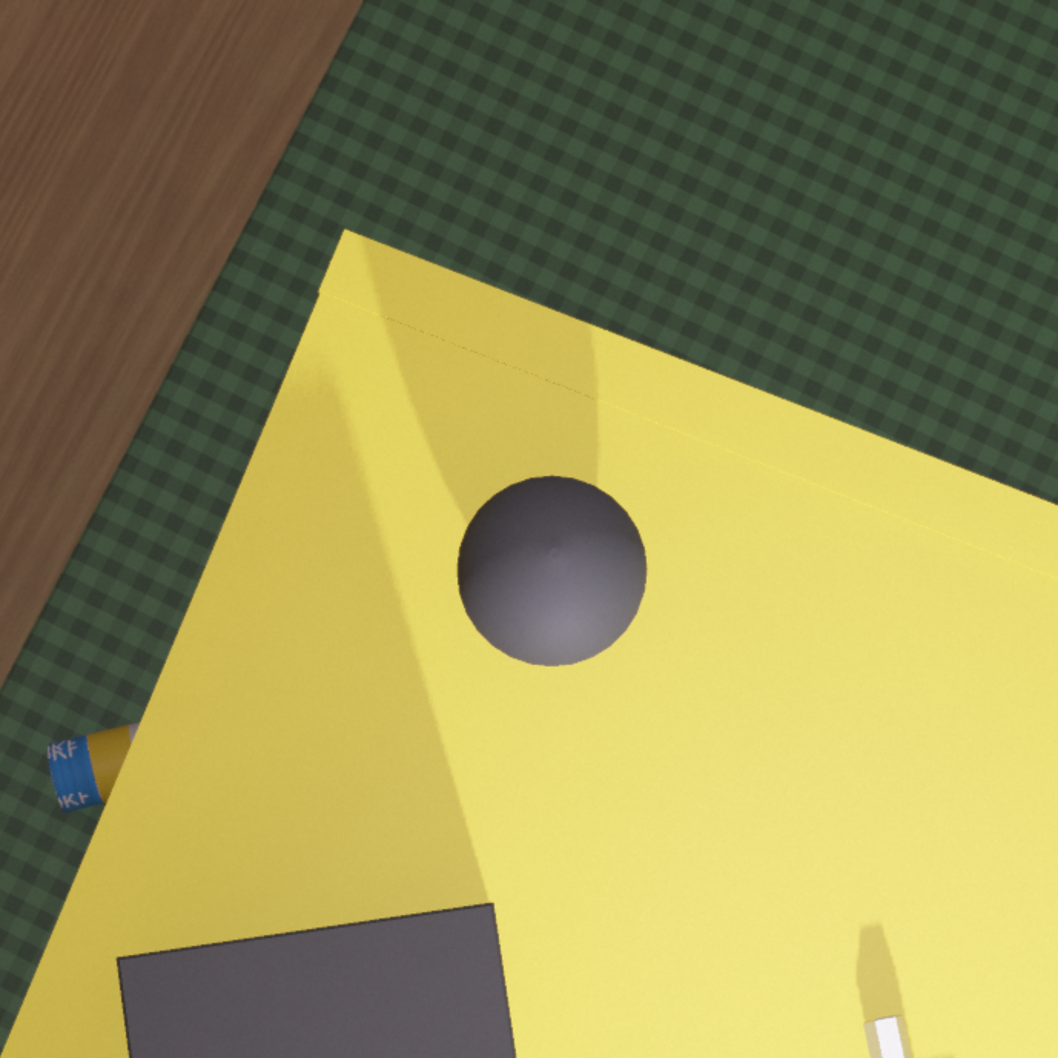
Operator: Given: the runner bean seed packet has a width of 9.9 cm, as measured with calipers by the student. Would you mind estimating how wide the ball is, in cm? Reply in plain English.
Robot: 4.3 cm, roughly.
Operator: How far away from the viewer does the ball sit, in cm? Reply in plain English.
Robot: Estimated at 65.6 cm.
